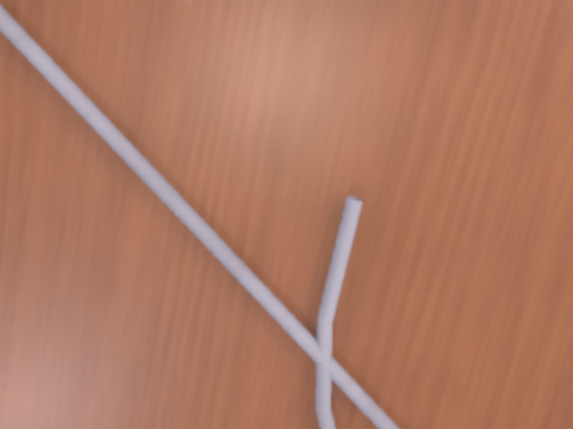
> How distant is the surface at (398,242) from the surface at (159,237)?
About 6.8 cm.
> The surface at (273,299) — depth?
It's about 21.8 cm away.
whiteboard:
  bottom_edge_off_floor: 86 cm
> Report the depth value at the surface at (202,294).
Estimated at 22.2 cm.
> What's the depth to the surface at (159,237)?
The depth is 21.7 cm.
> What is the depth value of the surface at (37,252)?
21.7 cm, roughly.
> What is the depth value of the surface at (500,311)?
22.6 cm, roughly.
